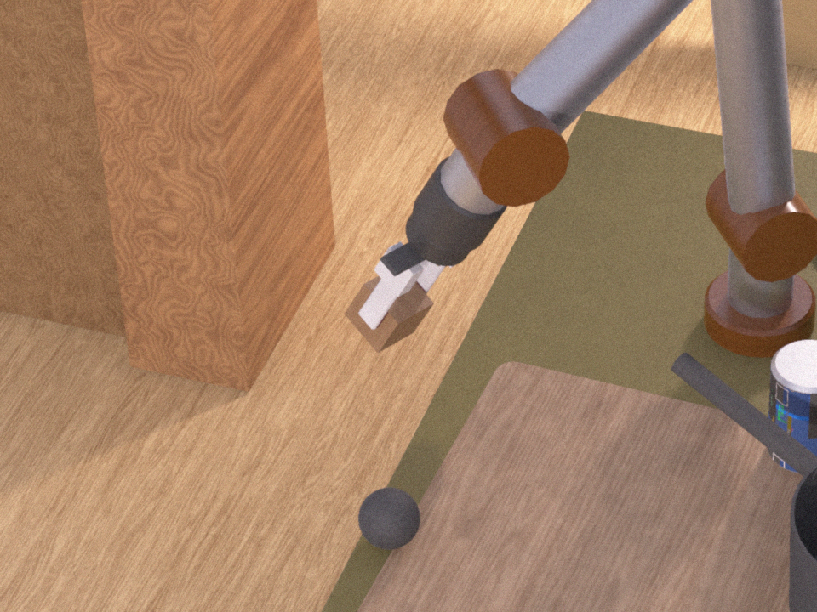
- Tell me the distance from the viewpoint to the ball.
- 2.8 metres
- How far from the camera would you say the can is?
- 2.84 metres
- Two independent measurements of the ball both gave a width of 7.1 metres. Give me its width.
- 7.1 metres can't be right. It looks like about 0.05 metres.
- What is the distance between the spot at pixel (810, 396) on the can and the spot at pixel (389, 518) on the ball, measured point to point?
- 0.4 metres
